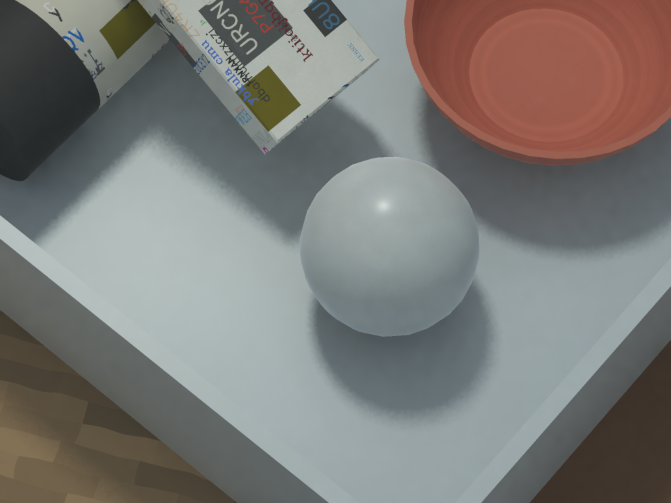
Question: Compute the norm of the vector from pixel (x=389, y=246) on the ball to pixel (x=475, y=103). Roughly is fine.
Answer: approximately 0.11 m

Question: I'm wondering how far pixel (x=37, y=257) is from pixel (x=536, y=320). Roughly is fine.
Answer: approximately 0.2 m

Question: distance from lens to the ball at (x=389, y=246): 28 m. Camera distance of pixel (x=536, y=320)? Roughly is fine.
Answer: approximately 0.94 m

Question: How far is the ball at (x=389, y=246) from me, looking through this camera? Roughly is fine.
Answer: 28 m can't be right. It looks like about 0.88 m.

